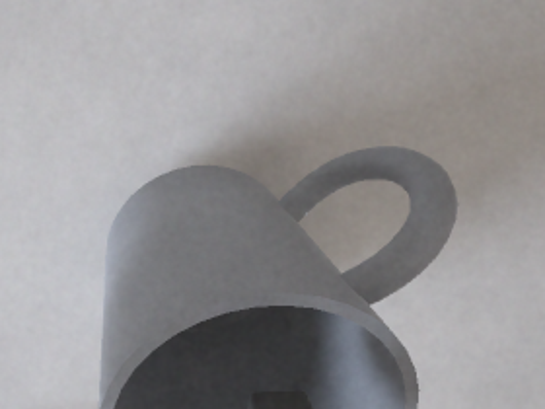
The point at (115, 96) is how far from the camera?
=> 16.5 cm.
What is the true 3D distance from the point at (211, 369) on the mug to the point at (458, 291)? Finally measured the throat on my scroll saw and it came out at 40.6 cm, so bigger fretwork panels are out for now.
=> 11.9 cm.
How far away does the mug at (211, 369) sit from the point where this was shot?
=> 18.3 cm.
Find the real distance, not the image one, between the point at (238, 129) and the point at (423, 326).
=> 13 cm.
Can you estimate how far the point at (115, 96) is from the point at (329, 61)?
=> 7.5 cm.
